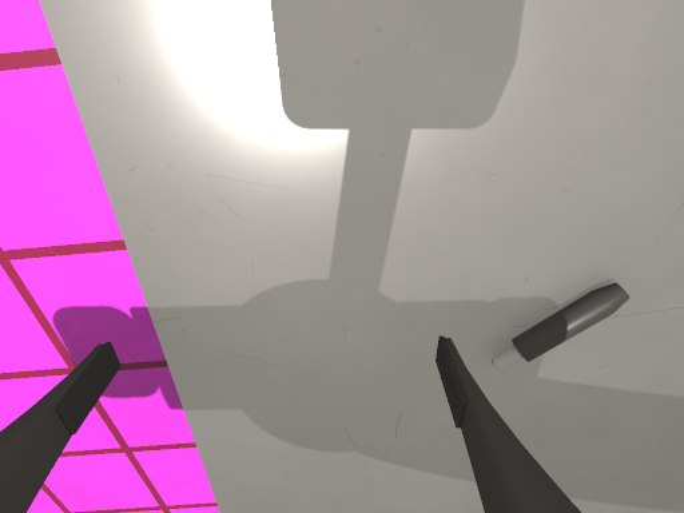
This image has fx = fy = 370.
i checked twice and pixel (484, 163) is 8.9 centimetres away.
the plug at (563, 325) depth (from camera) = 10.7 centimetres
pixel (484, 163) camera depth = 8.9 centimetres
